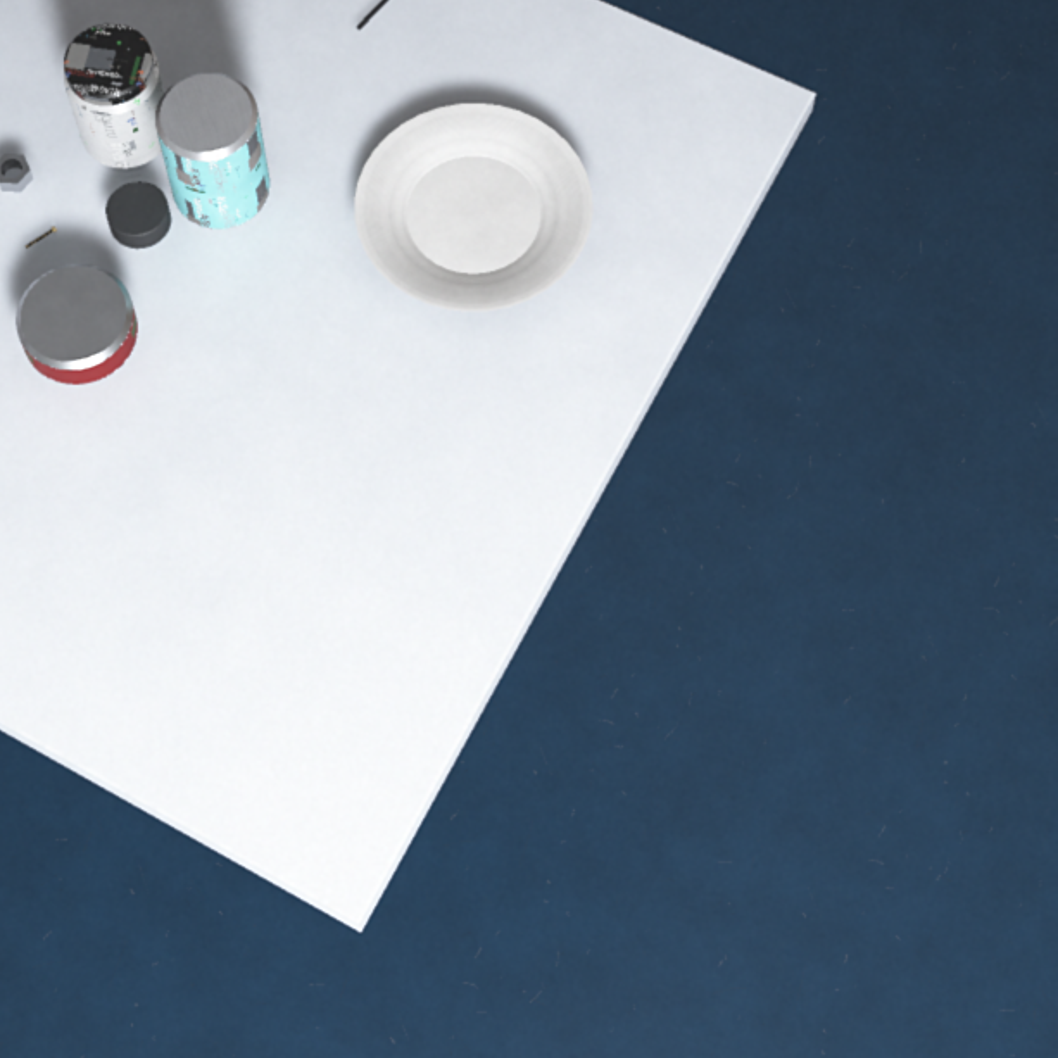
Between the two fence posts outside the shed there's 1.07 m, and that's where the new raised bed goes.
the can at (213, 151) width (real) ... 0.07 m.
